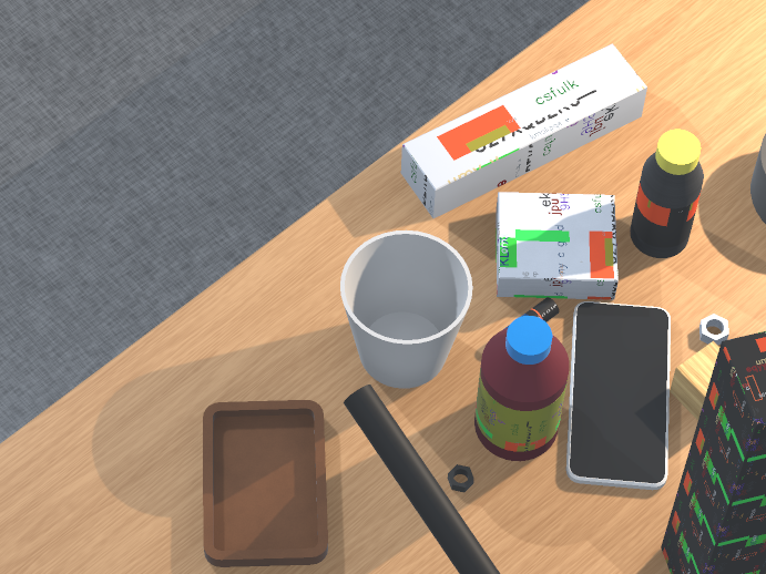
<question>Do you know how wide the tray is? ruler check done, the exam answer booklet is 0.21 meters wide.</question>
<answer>0.08 meters</answer>
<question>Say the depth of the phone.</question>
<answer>1.61 meters</answer>
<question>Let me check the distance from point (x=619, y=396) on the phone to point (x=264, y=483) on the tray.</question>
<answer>0.26 meters</answer>
